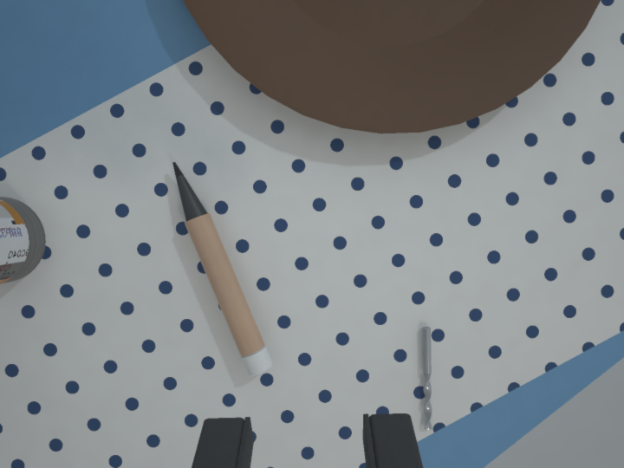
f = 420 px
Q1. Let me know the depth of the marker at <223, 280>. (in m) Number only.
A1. 0.23

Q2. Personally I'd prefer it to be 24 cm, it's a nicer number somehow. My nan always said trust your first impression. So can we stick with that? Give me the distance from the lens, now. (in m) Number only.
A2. 0.23

